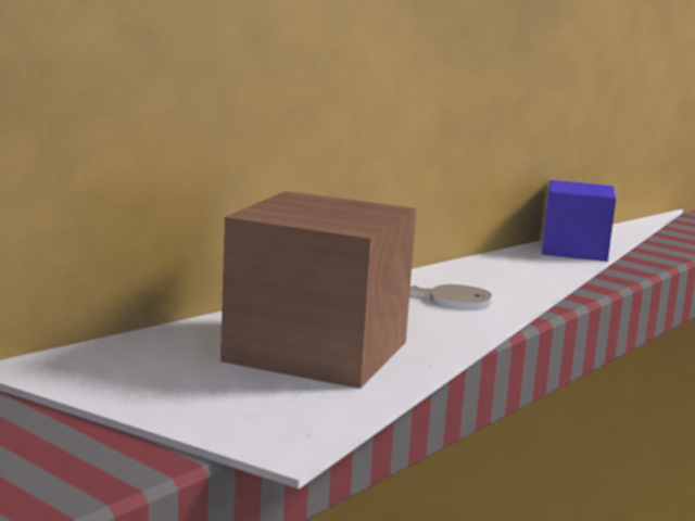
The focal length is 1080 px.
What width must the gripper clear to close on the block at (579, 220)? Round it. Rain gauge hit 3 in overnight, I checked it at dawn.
I'd say 1 in.
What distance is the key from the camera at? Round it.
Estimated at 14 in.
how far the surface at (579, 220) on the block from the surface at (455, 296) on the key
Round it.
I get 4 in.
